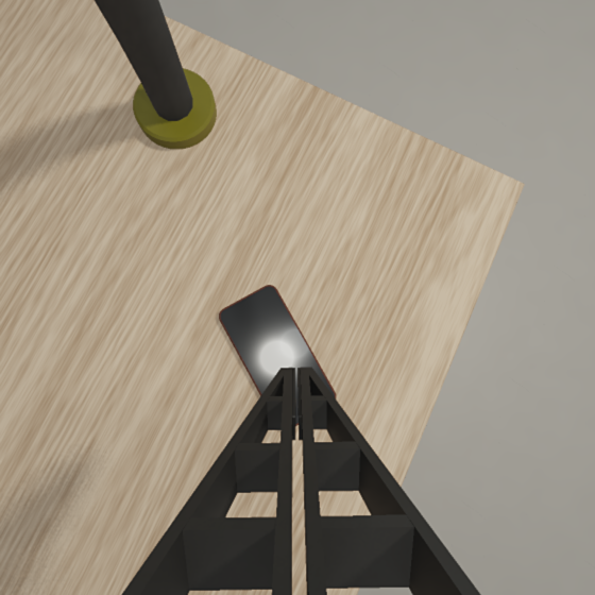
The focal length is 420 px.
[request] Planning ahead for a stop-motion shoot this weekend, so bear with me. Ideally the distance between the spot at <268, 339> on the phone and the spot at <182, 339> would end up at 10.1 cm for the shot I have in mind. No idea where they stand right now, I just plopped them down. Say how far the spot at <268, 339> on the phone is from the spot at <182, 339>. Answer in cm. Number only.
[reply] 9.2
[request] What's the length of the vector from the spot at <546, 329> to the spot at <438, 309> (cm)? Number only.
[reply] 91.6
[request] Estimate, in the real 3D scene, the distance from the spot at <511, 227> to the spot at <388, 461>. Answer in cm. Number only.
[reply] 102.6
